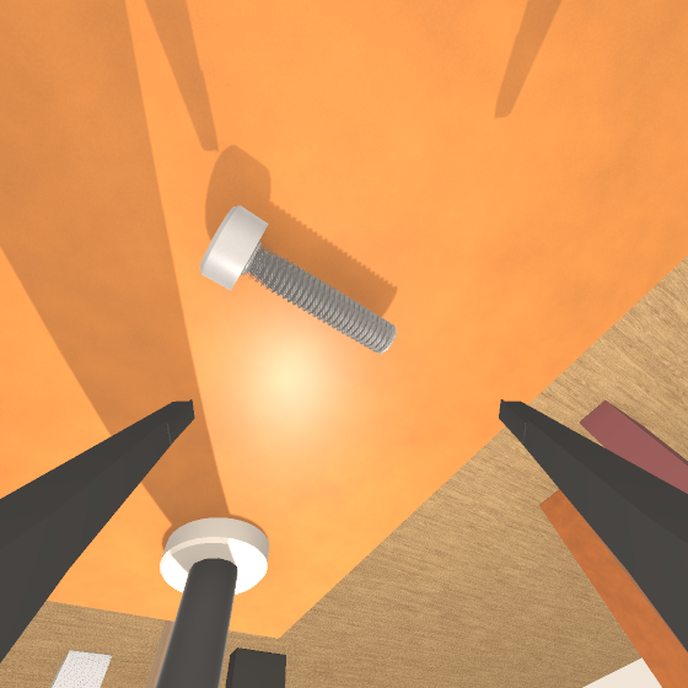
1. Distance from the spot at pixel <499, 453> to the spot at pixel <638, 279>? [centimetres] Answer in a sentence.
That's roughly 151.9 centimetres.
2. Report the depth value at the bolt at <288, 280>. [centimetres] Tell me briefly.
Approximately 16.8 centimetres.
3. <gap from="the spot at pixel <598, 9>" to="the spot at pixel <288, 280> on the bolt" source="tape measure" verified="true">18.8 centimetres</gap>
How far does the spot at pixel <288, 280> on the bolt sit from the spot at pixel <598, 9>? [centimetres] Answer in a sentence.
It comes to 18.8 centimetres.
